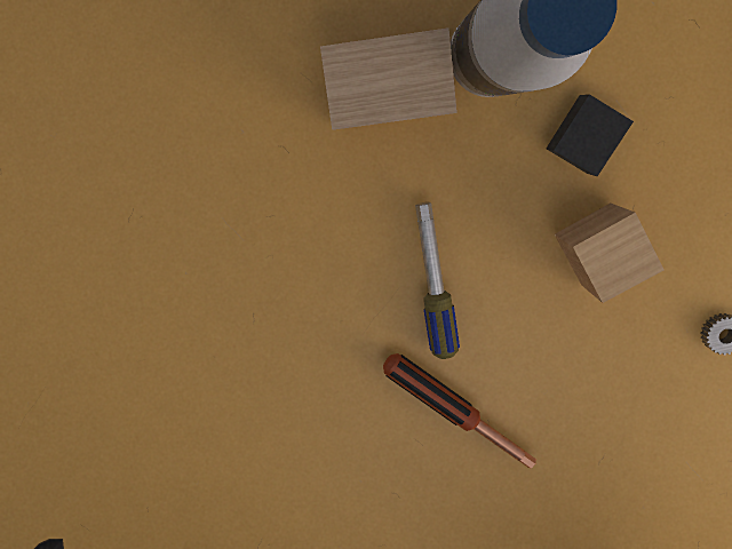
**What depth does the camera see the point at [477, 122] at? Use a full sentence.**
The camera depth at the point at [477, 122] is 14.6 in.

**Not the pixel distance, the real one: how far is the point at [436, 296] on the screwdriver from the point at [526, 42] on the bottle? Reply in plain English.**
Straight-line distance, the point at [436, 296] on the screwdriver to the point at [526, 42] on the bottle: 7.2 in.

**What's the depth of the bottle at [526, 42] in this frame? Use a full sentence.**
The camera is separated from the bottle at [526, 42] by 9 in.

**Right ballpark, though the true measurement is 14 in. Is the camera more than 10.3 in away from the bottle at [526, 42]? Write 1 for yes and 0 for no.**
1

